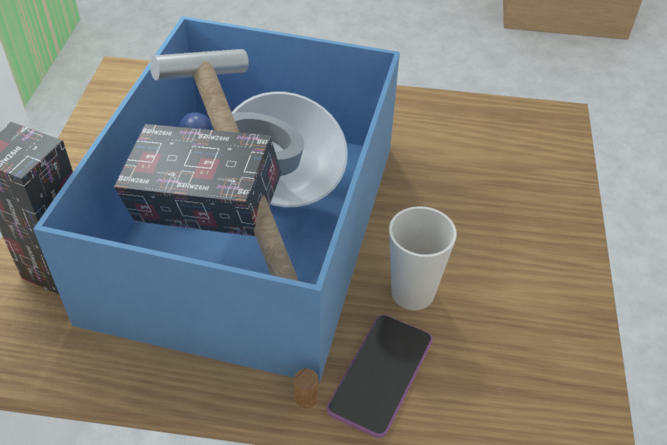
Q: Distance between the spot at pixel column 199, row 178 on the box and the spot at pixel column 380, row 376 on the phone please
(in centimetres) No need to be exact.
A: 29
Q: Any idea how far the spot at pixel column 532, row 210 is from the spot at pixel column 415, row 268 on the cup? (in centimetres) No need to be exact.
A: 27
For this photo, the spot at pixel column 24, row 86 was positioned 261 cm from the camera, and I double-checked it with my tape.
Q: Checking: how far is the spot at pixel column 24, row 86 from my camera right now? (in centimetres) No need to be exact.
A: 261
